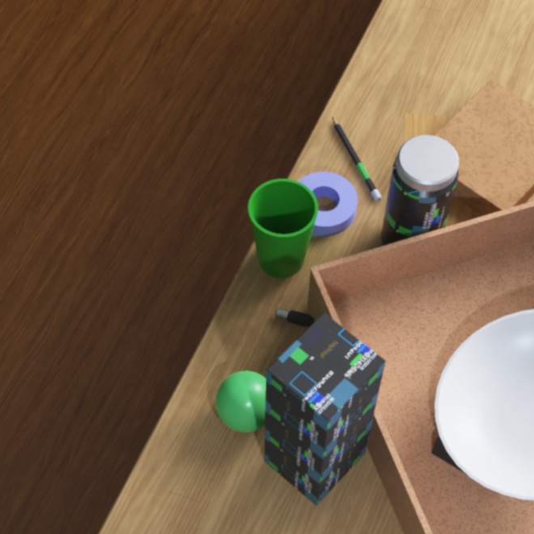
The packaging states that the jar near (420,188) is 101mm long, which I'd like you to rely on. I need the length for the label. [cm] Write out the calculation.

Actual span ≈ 10.1 cm, as given
No estimate is needed, so the answer is 10.1 cm.
